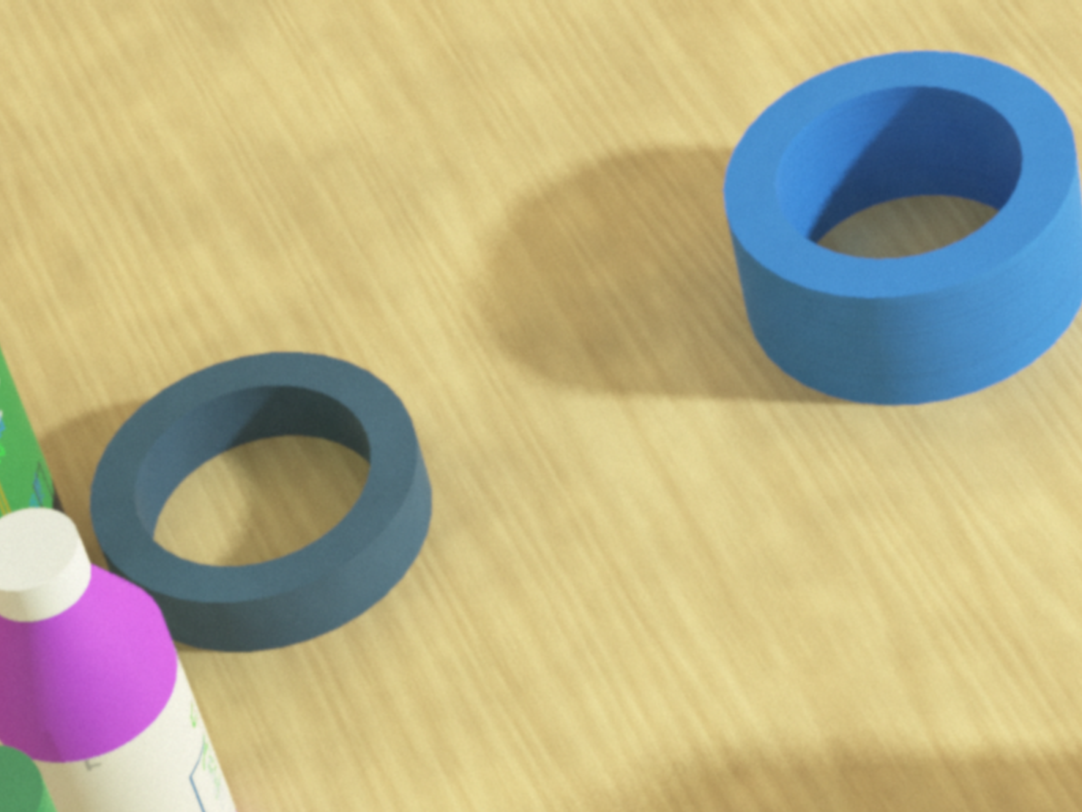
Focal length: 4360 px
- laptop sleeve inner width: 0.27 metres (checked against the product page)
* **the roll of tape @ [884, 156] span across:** 0.11 metres.
